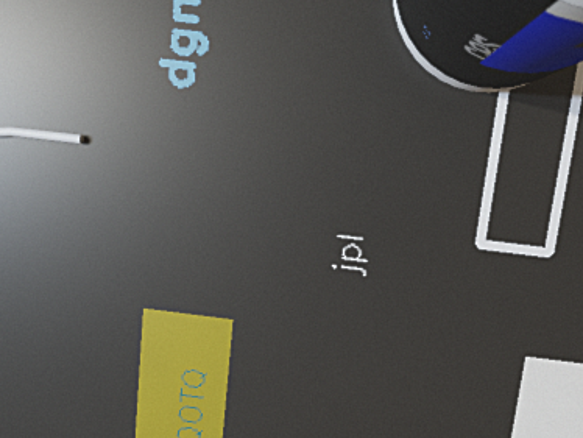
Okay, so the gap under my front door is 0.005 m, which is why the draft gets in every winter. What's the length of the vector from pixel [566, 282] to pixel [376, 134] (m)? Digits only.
0.092
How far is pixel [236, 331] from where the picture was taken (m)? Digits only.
0.244
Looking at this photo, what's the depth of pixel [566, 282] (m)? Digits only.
0.225
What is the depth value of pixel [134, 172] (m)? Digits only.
0.242
